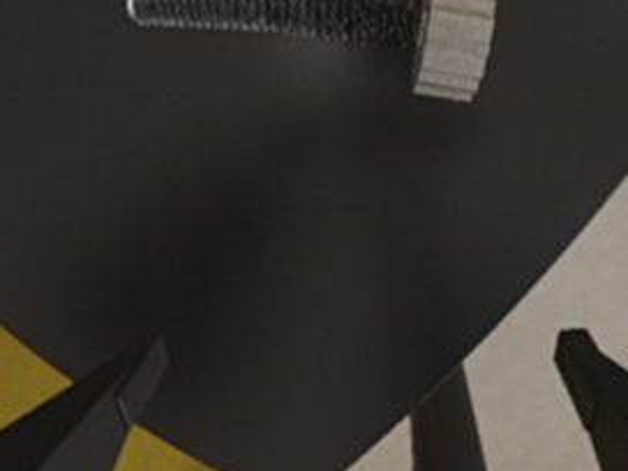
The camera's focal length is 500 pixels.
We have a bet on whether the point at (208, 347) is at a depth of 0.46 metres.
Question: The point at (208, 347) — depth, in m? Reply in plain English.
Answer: The z-distance from the camera to the point at (208, 347) is 0.25 metres.

